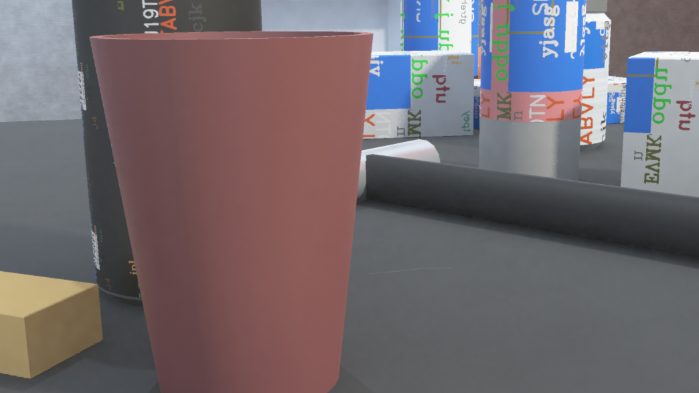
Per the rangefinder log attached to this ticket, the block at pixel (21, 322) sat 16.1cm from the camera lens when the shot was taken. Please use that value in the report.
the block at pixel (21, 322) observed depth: 16.1cm
